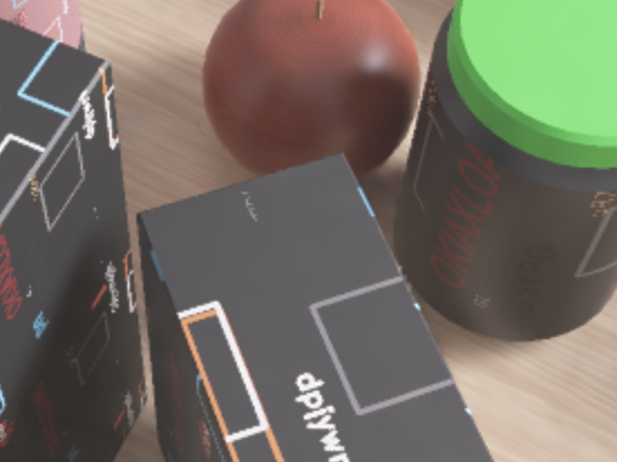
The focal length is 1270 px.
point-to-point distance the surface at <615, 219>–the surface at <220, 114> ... 14.2 cm
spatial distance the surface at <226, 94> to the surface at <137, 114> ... 7.1 cm
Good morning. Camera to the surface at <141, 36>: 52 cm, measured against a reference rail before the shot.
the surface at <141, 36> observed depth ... 52 cm
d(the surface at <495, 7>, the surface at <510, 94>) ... 3.2 cm
